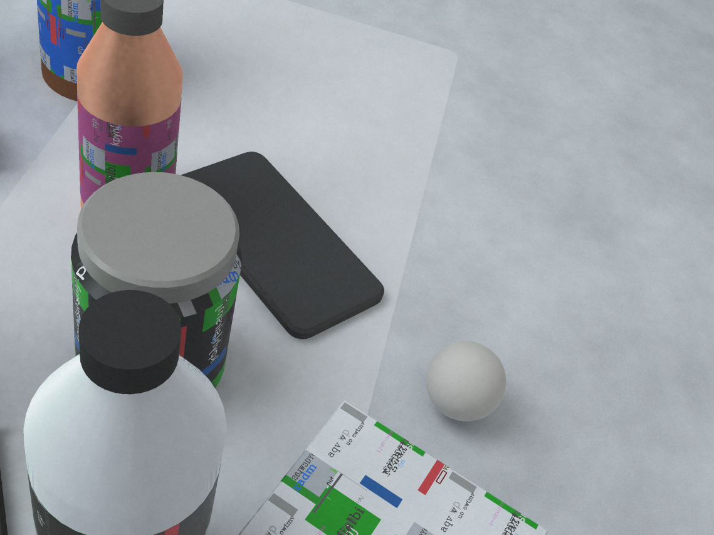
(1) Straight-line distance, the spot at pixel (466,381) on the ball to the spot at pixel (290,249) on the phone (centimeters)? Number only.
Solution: 14.1
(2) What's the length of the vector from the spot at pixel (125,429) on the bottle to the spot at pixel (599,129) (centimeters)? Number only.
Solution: 52.2
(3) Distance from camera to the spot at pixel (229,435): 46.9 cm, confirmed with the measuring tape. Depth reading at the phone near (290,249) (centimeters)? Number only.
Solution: 55.4
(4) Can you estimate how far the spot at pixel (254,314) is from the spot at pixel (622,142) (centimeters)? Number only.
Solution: 35.3
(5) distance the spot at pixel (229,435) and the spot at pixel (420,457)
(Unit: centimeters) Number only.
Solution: 10.5
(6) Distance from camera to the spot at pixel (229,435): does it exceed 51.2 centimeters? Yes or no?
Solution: no
